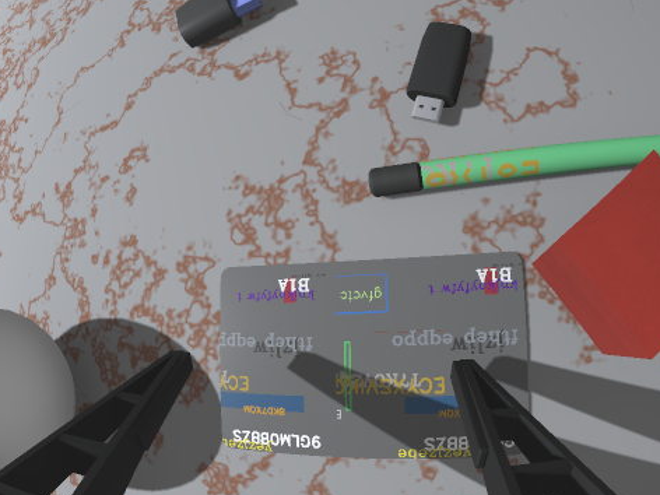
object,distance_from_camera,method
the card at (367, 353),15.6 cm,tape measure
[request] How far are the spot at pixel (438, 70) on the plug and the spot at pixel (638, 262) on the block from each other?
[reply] 10.3 cm
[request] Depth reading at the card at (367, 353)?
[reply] 15.6 cm
